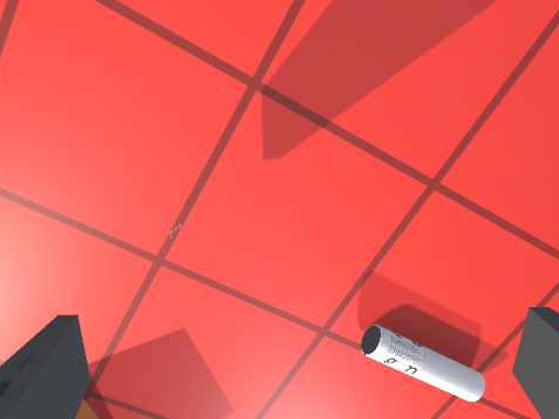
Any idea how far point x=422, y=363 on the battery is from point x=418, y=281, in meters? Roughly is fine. I get 0.03 metres.
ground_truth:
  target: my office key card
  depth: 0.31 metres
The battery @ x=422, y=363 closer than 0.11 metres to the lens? No
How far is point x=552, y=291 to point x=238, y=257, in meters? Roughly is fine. I get 0.1 metres.
